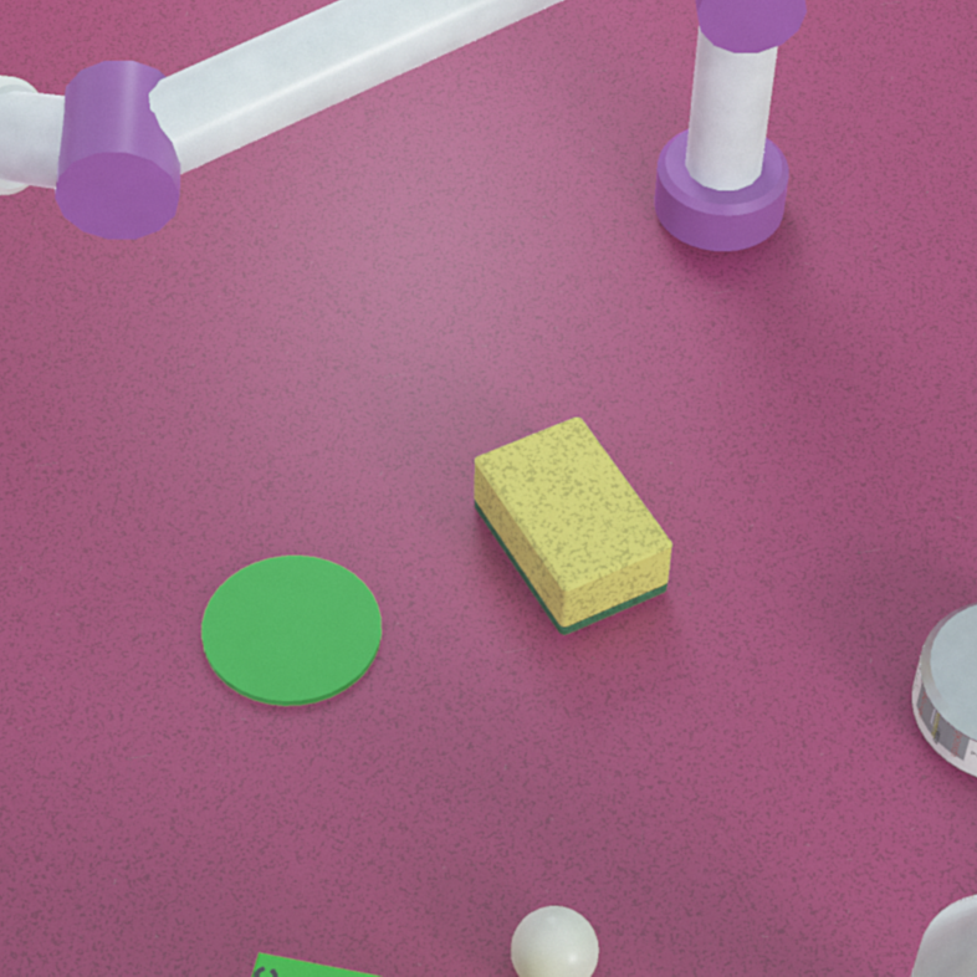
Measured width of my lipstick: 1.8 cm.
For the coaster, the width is 8.4 cm.
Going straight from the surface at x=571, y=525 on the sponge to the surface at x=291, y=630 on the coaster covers 14.2 cm.
